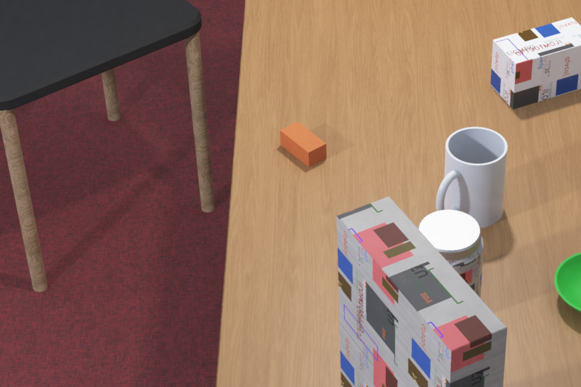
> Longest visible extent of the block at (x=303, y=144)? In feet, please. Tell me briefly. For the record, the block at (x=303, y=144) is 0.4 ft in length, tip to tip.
0.4 ft end to end.
